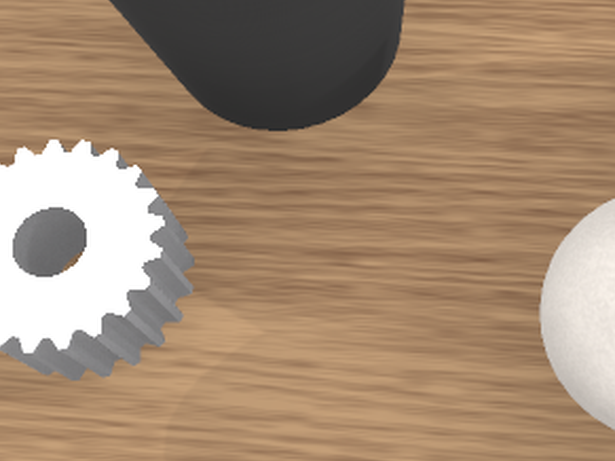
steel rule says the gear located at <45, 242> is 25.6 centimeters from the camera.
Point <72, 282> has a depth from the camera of 23.5 centimeters.
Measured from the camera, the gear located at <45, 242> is 25.6 centimeters away.
